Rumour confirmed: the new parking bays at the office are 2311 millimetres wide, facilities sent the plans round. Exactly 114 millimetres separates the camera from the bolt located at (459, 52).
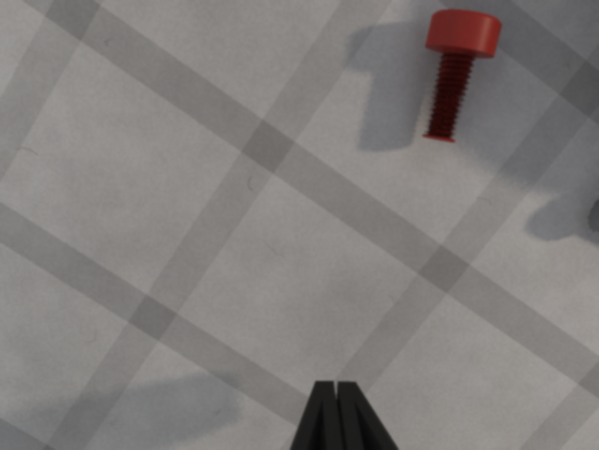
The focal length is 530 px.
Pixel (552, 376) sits 144 millimetres from the camera.
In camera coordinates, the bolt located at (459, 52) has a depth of 114 millimetres.
